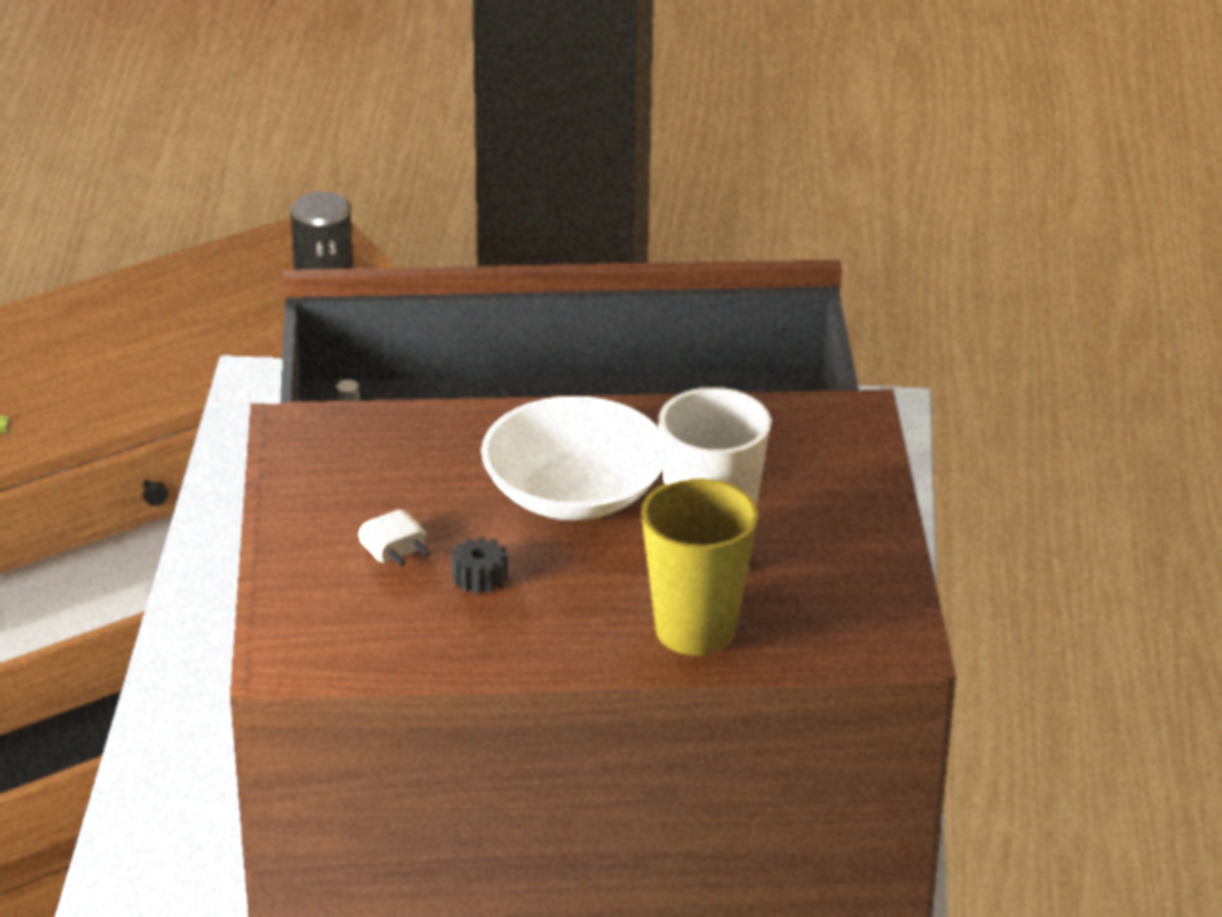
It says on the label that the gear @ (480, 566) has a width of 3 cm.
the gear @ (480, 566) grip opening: 3 cm
